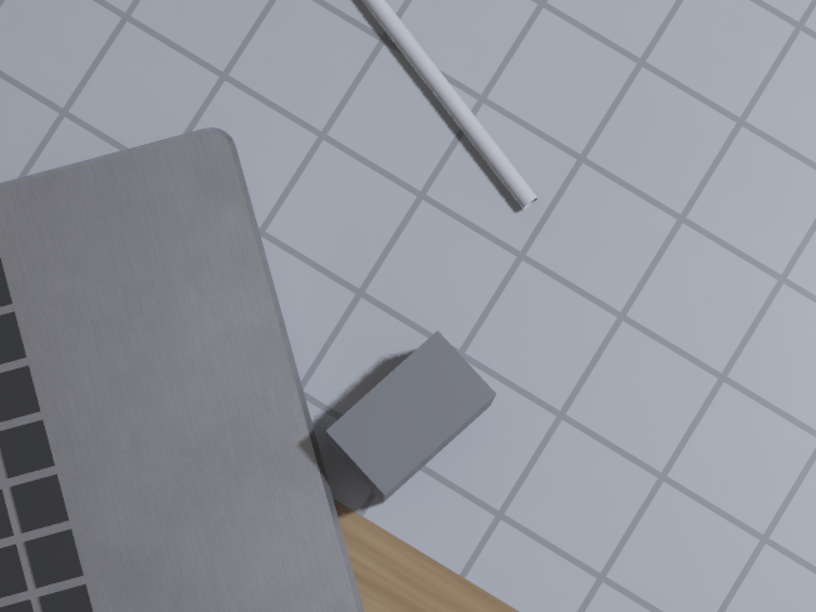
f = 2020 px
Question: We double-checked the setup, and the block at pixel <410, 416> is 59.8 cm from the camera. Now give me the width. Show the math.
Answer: Depth = 59.8 cm (your figure)
Edge pixels: (379, 382), (440, 449)
Apparent size = sqrt((440 - 379)^2 + (449 - 382)^2) = 91 px
Real size = depth * apparent size / focal length = 59.8 * 91 / 2020 = 2.7 cm
